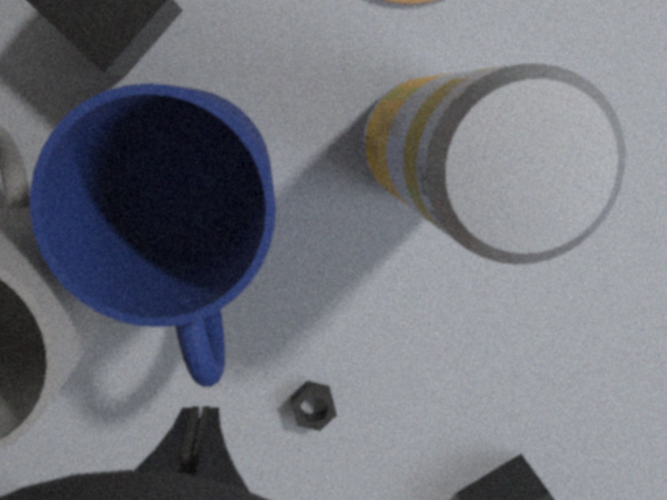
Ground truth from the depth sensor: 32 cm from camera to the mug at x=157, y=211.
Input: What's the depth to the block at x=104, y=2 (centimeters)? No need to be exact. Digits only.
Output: 26
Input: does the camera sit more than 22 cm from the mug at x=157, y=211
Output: yes
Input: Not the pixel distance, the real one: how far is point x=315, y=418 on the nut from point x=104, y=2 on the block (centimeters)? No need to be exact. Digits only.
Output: 20
